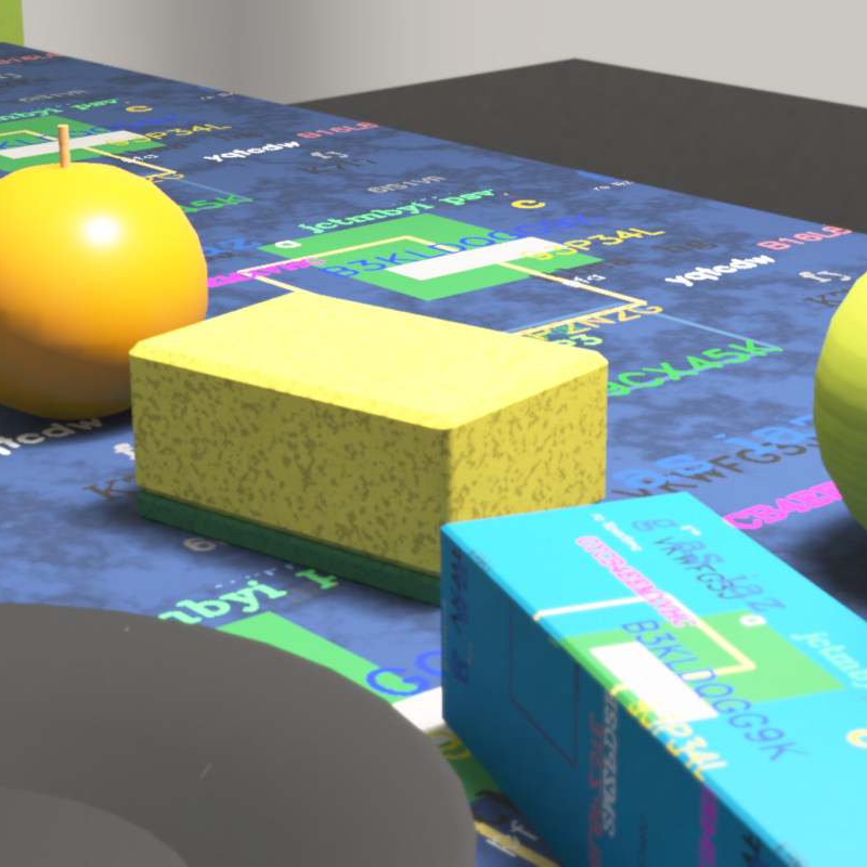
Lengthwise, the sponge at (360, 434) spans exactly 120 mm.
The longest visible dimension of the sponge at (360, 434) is 120 mm.
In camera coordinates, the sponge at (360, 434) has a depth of 534 mm.
